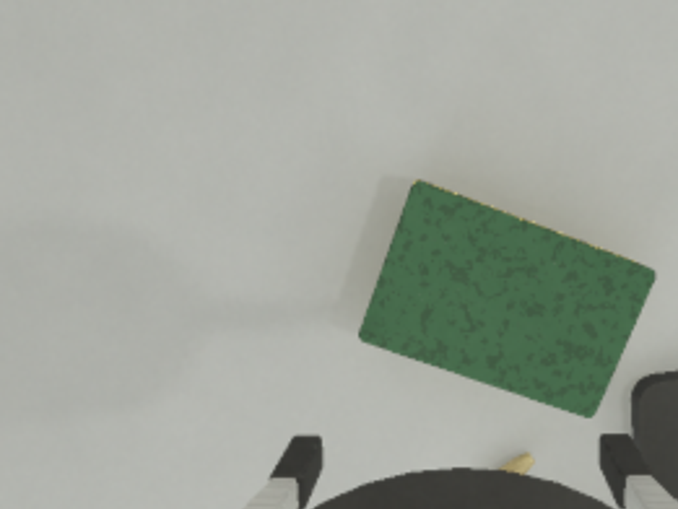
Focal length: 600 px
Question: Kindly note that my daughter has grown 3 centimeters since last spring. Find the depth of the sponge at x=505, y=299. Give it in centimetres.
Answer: Approx. 22.1 centimeters

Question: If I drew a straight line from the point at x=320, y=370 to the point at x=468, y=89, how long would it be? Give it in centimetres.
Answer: Approx. 13.2 centimeters

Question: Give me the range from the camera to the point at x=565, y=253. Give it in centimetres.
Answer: Approx. 21.5 centimeters

